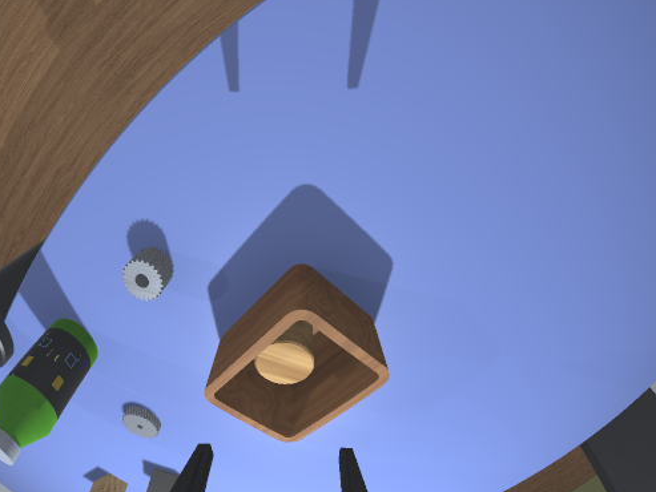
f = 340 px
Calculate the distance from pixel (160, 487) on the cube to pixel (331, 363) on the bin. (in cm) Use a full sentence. The Euclidean distance from pixel (160, 487) on the cube to pixel (331, 363) on the bin measures 29.2 centimeters.
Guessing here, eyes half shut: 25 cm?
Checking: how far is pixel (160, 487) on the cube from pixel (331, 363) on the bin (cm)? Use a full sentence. In the real scene, pixel (160, 487) on the cube and pixel (331, 363) on the bin are separated by 29.2 centimeters, point to point.
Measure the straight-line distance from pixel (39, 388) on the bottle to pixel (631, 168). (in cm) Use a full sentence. The distance from pixel (39, 388) on the bottle to pixel (631, 168) is 51.1 centimeters.
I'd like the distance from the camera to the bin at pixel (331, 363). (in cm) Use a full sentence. The distance between the lens and the bin at pixel (331, 363) is 24.4 centimeters.
